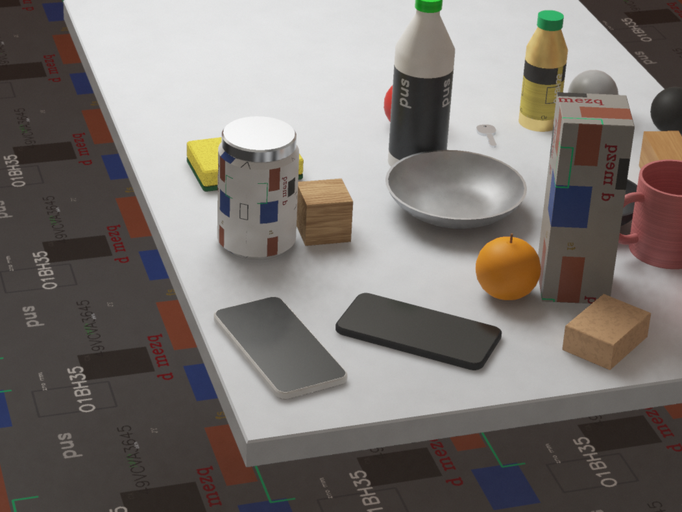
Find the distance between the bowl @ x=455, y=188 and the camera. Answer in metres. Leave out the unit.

2.07

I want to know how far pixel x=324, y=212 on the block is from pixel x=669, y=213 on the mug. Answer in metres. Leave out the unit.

0.35

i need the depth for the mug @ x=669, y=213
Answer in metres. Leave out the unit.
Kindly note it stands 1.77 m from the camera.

1.77

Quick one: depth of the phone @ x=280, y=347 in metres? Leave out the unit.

1.64

